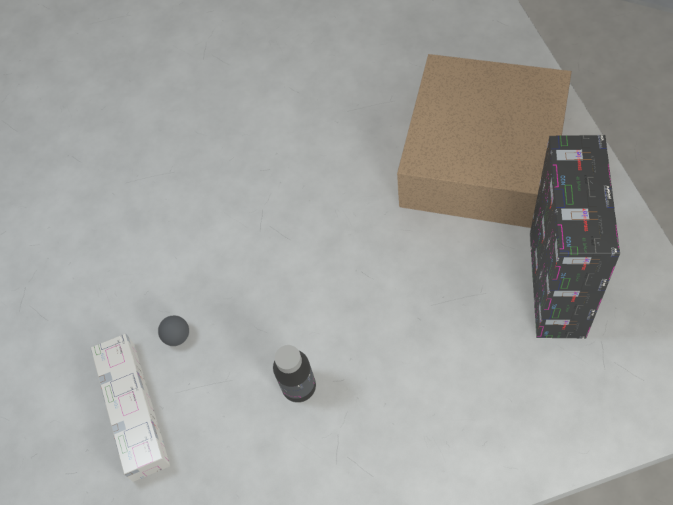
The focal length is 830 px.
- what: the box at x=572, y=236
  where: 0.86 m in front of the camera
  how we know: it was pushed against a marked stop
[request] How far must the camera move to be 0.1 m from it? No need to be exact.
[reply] 0.76 m
